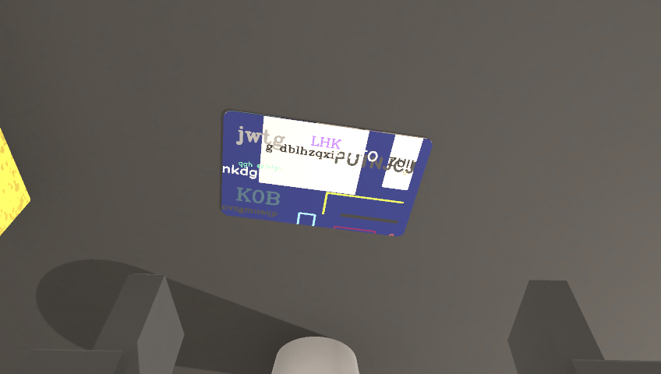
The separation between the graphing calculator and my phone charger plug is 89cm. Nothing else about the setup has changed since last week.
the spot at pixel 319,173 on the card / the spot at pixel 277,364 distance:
12.7cm
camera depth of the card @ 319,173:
20.5cm
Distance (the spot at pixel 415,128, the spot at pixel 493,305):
11.9cm
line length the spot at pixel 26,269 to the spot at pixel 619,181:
28.8cm
